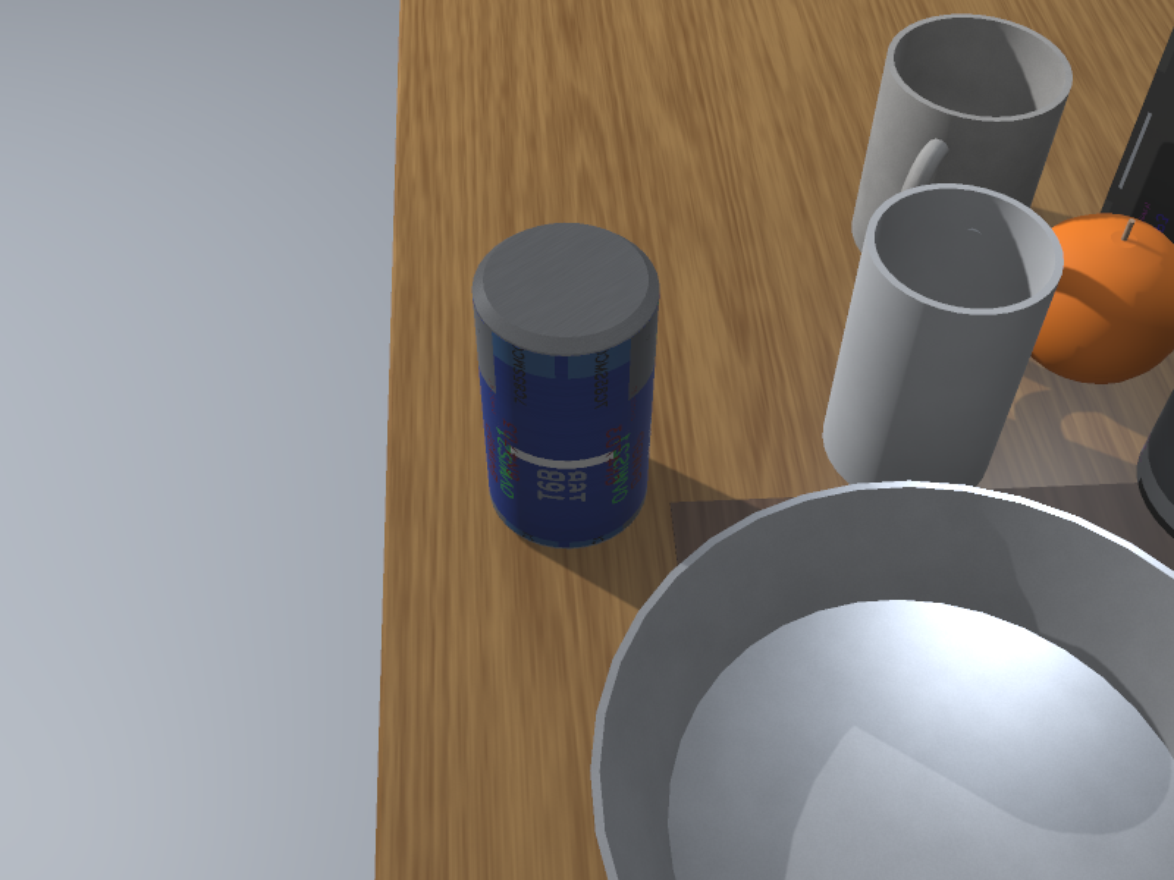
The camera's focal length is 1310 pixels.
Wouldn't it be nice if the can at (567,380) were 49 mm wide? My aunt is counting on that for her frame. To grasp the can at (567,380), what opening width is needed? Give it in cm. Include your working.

Depth ≈ 47.8 cm
Edges: (480, 385), (652, 385)
Span in pixels = 652 - 480 = 172 px
True span = depth · span in pixels / focal length = 47.8 · 172 / 1310 = 6.3 cm
